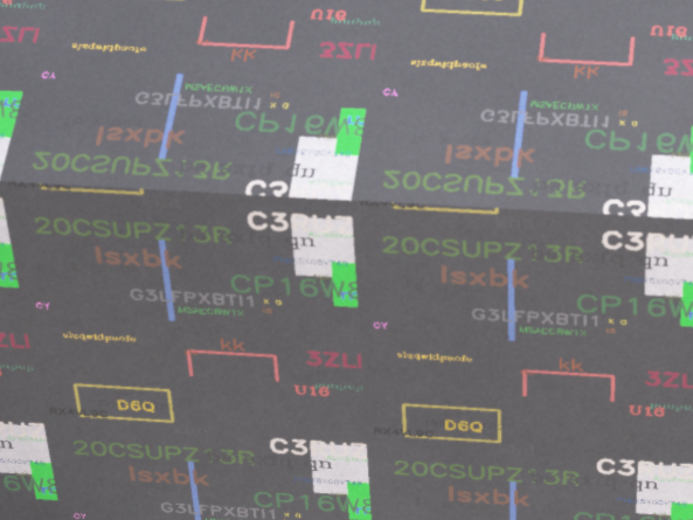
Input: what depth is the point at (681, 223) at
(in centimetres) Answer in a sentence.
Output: I'd say 43.4 centimetres.
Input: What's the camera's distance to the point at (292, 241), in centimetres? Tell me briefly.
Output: 44.6 centimetres or so.
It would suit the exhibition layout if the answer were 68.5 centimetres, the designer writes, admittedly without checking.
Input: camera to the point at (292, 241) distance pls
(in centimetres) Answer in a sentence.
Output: The point at (292, 241) sits about 44.6 centimetres away.
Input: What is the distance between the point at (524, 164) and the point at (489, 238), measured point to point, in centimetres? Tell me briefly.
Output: Close to 1.2 centimetres.
